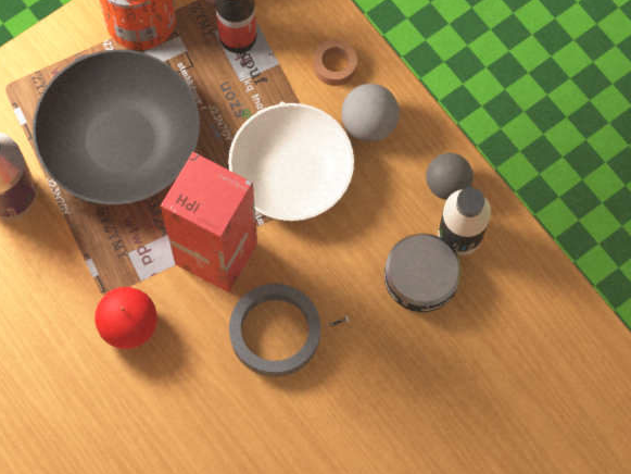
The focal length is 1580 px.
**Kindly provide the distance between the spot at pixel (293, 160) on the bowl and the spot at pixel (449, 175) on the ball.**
0.18 m

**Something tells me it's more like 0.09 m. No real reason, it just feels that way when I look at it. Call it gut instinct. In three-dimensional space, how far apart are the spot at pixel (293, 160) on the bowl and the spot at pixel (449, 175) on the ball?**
0.18 m

